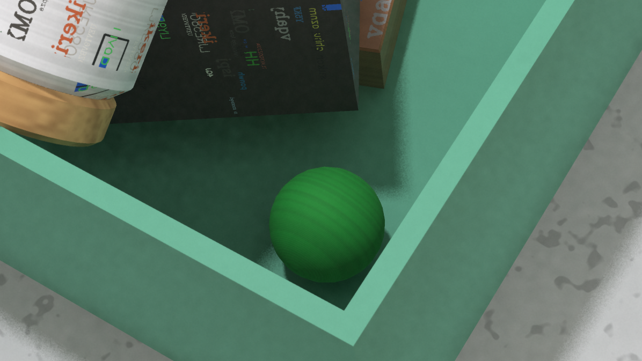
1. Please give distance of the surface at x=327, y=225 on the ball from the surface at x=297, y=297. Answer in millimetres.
100 mm
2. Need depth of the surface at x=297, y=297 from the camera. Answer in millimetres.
339 mm
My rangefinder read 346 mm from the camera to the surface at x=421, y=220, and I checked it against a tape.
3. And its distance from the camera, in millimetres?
346 mm
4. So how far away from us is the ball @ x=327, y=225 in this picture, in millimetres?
438 mm
